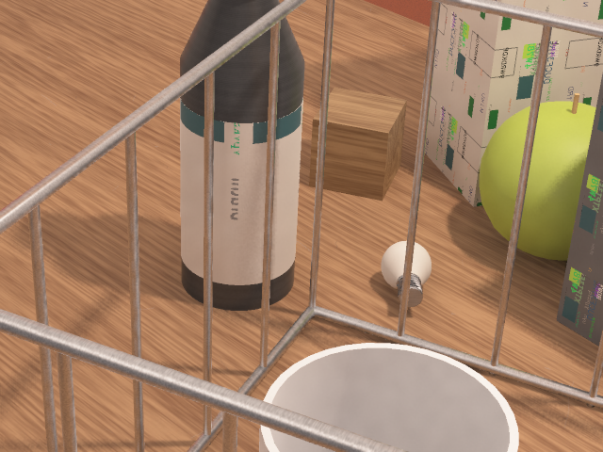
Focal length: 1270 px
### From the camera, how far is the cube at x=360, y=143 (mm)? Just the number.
685

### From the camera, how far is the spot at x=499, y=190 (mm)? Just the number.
627

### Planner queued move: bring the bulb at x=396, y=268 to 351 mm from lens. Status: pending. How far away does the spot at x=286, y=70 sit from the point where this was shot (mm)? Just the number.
552

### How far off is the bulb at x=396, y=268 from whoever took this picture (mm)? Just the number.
612

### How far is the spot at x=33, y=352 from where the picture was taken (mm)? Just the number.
574

